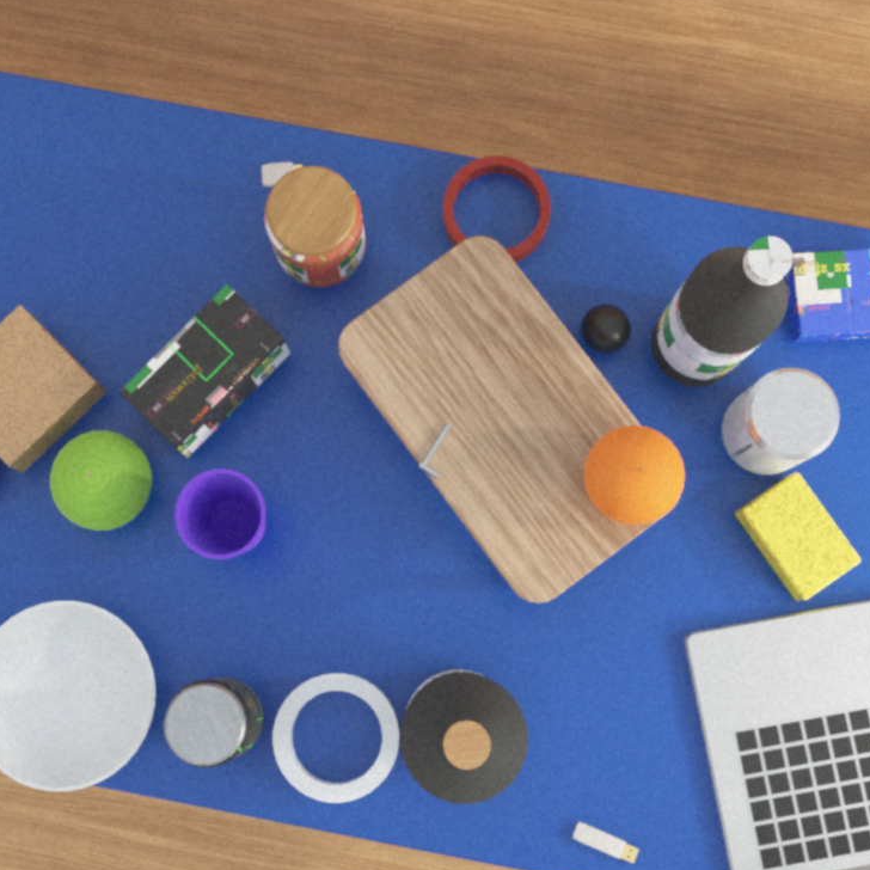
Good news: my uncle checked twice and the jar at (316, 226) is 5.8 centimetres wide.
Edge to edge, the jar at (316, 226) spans 5.8 centimetres.
